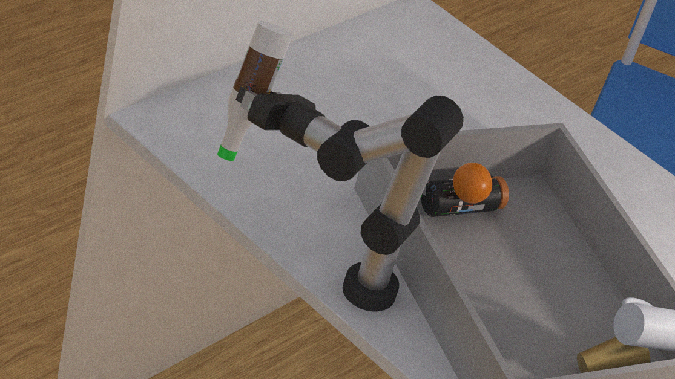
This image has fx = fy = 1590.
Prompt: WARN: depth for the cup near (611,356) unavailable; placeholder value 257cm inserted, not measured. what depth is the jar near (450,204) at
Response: 283cm

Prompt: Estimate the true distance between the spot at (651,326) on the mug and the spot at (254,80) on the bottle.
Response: 74cm

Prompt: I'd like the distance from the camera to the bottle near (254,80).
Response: 256cm

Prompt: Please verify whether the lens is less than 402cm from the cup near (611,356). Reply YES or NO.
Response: YES

